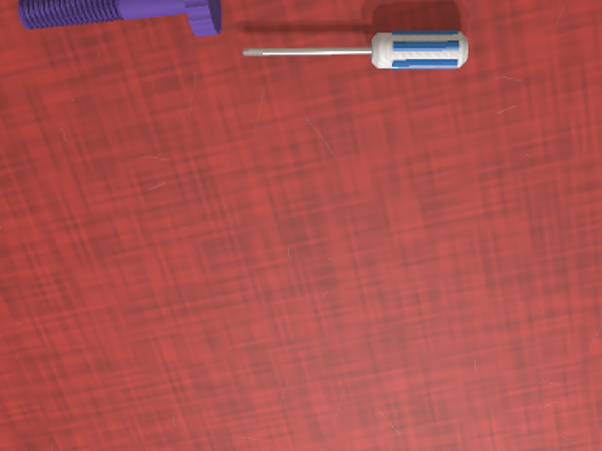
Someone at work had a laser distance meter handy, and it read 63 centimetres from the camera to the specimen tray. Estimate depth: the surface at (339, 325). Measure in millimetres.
443 mm
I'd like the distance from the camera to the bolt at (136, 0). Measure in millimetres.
348 mm
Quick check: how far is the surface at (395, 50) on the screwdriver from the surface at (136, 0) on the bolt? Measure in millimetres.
127 mm
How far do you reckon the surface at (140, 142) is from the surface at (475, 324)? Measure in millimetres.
222 mm
